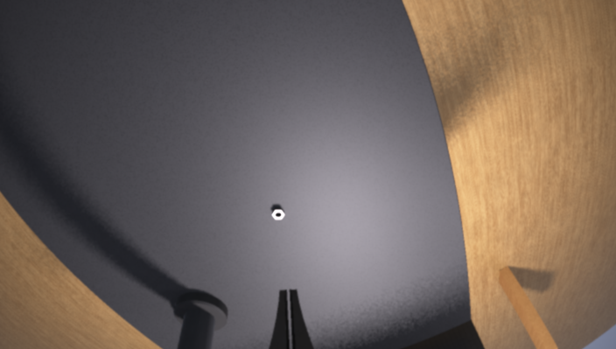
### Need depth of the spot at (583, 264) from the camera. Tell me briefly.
Roughly 64.2 inches from the viewpoint.

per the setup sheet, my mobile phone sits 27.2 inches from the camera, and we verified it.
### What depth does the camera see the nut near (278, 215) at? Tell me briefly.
About 15.4 inches.

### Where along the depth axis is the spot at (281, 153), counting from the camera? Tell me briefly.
I'd estimate 13.9 inches.

